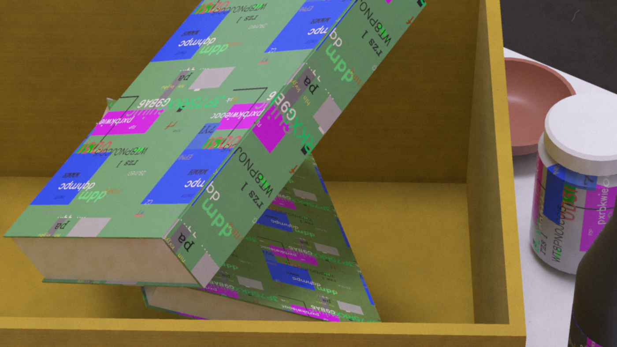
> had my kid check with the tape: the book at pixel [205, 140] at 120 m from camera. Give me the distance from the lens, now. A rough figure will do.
That 120 m doesn't fit this picture. I'd estimate 123cm.
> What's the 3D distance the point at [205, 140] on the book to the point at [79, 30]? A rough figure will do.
22cm
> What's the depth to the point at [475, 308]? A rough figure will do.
141cm
